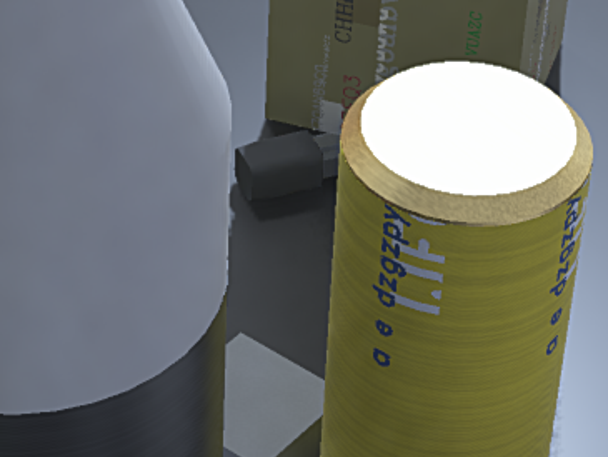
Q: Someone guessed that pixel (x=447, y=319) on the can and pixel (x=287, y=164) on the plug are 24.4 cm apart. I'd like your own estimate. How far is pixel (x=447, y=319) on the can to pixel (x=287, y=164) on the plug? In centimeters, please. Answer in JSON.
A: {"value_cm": 18.9}
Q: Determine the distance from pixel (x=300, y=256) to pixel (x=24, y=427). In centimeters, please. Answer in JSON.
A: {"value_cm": 26.7}
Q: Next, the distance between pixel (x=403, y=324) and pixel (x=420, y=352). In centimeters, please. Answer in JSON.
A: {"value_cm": 0.8}
